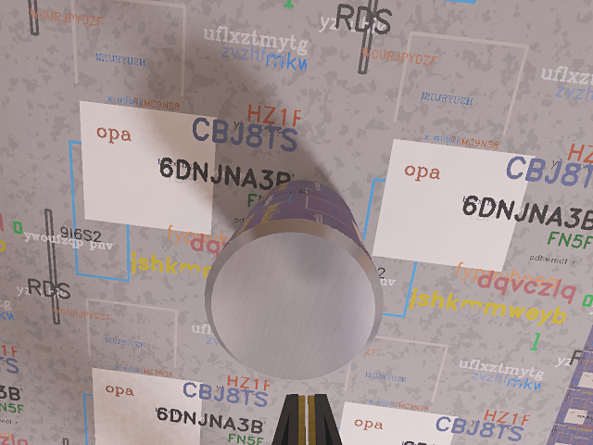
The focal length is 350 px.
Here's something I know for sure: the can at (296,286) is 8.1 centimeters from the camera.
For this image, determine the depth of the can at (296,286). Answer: 8.1 centimeters
